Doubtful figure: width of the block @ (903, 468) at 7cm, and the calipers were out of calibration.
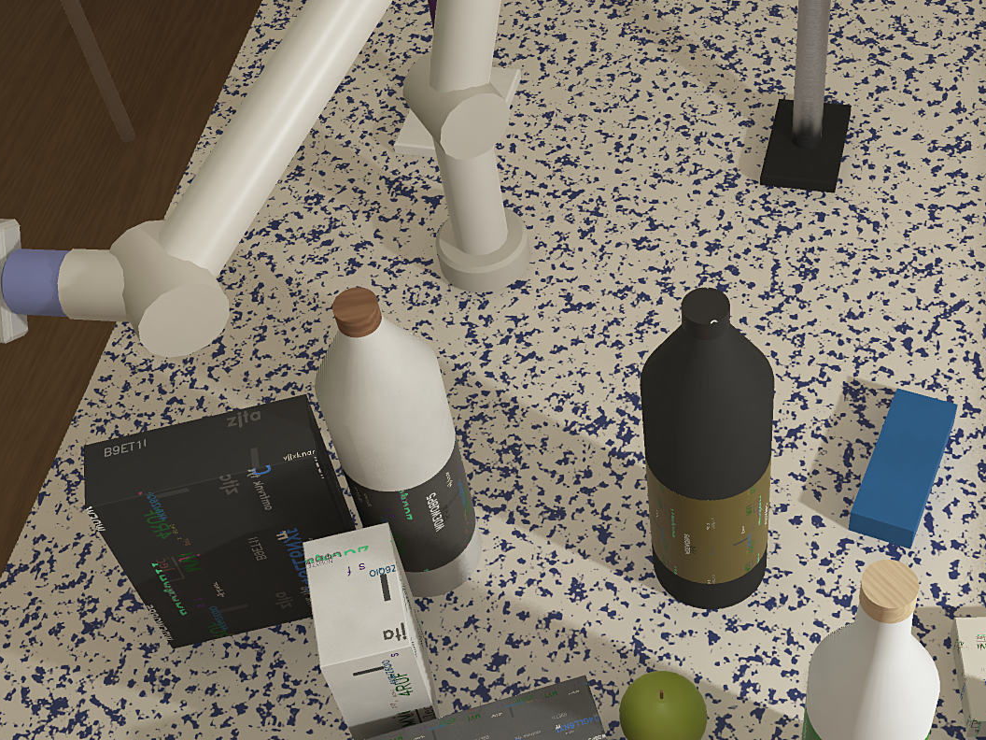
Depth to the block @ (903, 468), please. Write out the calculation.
Physical size ≈ 4.9 cm
Endpoints: (871, 456), (934, 478)
Size in pixels = √((934 - 871)² + (478 - 456)²) = 67 px
Focal length ≈ 1480 px
Distance from the camera = focal length × physical size / size in pixels = 1480 × 4.9 / 67 = 108.2 cm
